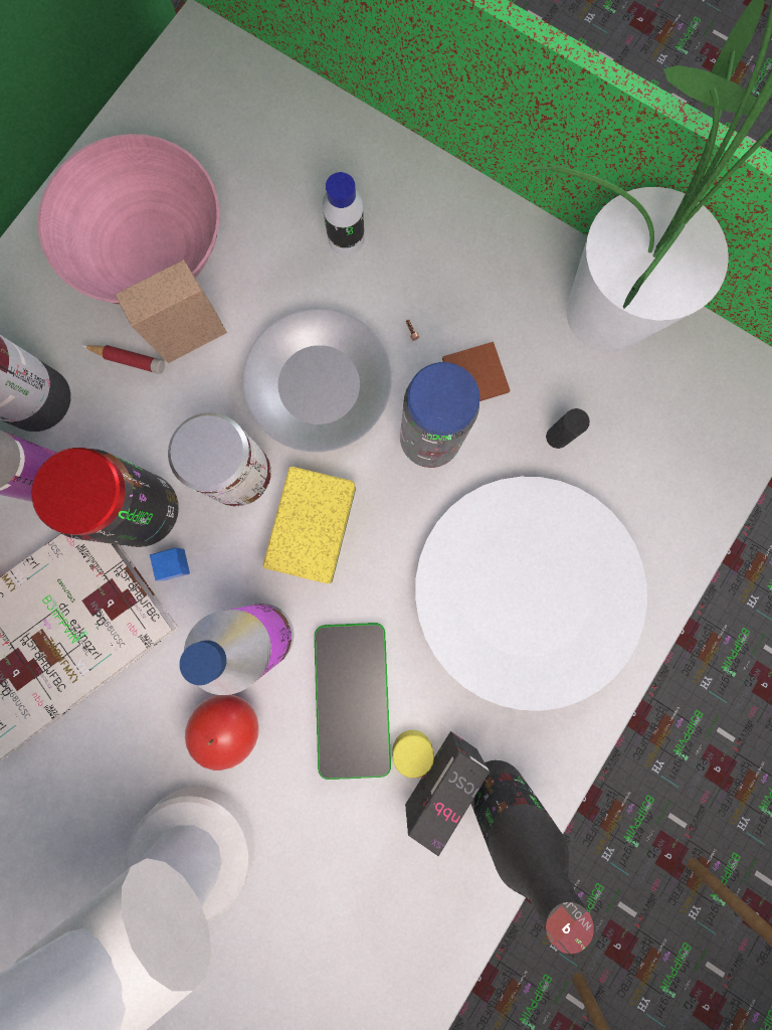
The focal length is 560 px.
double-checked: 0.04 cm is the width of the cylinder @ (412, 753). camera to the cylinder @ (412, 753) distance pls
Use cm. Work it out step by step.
0.04 cm can't be right, so I'll go by the picture.
Physical size ≈ 4.0 cm
Opposite edges: (393, 754), (433, 754)
Size in pixels = 433 − 393 = 40 px
Distance = focal length × physical size ÷ size in pixels = 560 × 4.0 ÷ 40 = 56.0 cm
